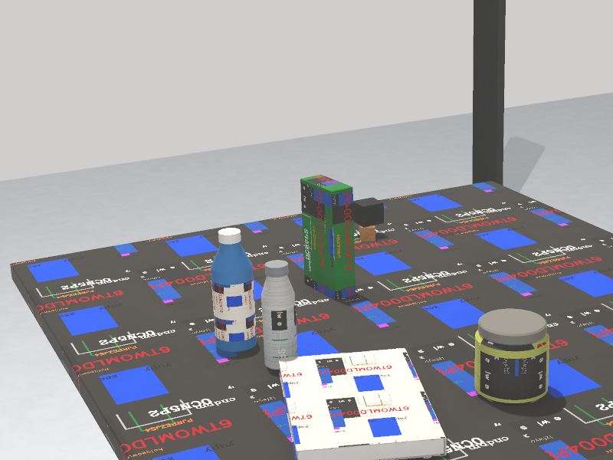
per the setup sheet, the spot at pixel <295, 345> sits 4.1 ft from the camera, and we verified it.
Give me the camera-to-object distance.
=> It's 4.1 ft away.
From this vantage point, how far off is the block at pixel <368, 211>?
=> It's 5.3 ft away.
